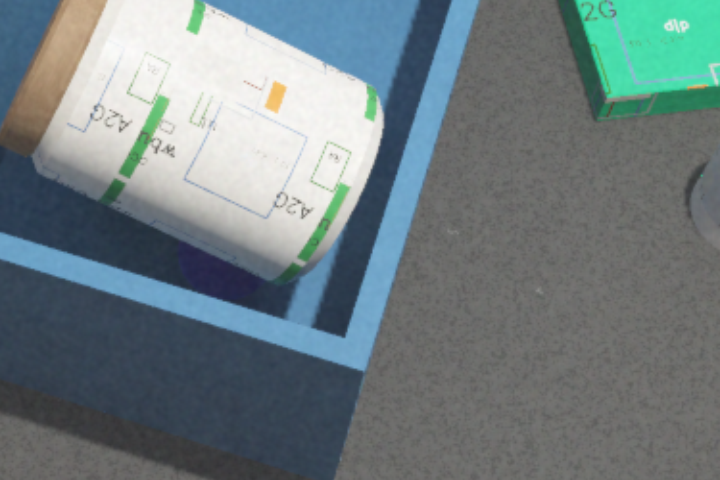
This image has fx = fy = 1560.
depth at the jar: 57 cm
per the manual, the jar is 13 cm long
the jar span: 13 cm
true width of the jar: 8.4 cm
